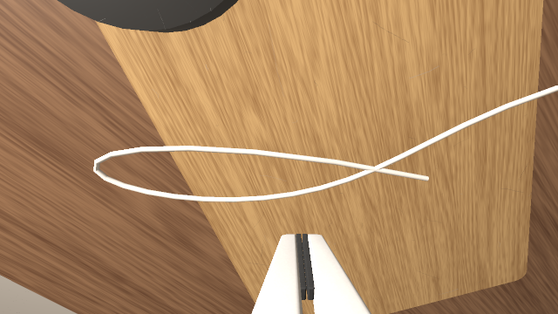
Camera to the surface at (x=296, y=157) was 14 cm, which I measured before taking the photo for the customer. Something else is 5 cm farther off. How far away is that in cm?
19
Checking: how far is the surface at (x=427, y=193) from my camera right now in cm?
16
